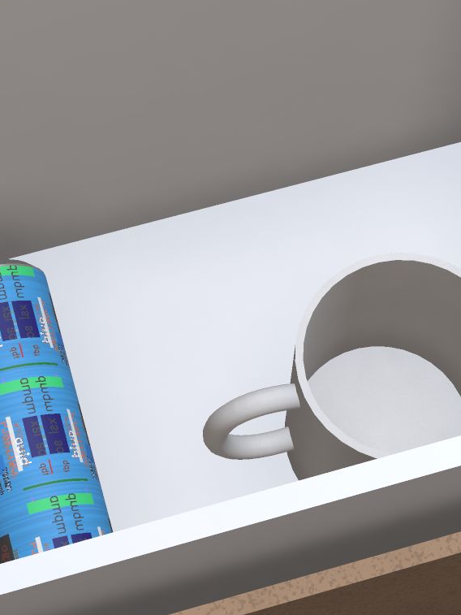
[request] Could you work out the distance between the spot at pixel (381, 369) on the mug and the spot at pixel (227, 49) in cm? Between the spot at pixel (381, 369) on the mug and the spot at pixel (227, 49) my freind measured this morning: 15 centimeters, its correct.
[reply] 15 centimeters
